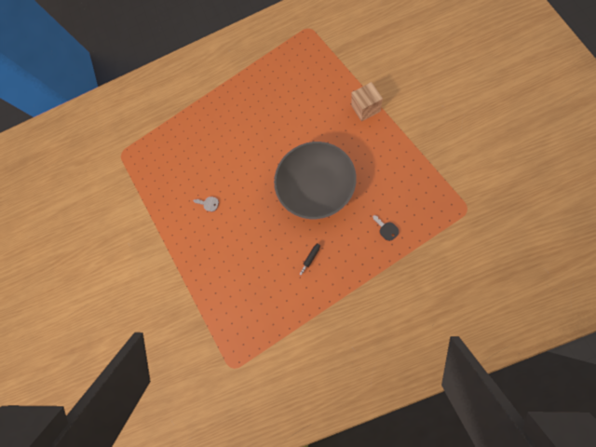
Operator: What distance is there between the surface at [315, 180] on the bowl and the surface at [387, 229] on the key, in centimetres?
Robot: 12.5
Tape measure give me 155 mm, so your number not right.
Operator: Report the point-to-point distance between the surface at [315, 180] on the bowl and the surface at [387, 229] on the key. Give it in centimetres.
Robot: 15.5
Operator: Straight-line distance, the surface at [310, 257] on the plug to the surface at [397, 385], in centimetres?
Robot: 23.5
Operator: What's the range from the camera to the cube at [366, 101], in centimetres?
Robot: 54.7
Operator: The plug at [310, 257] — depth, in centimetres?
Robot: 52.6
